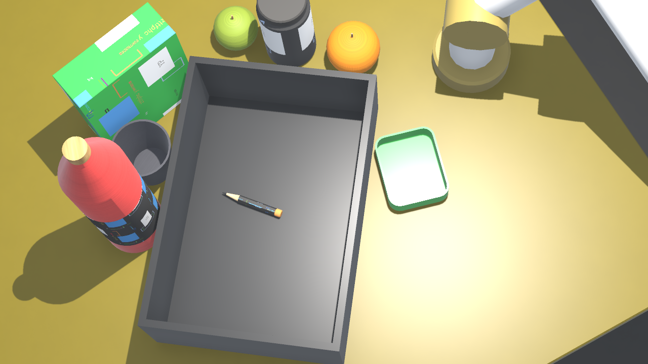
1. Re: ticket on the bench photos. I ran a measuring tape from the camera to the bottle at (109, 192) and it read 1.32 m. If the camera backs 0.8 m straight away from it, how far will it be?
2.12 m
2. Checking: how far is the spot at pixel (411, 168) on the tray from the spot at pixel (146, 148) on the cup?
0.39 m
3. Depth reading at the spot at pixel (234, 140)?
1.59 m
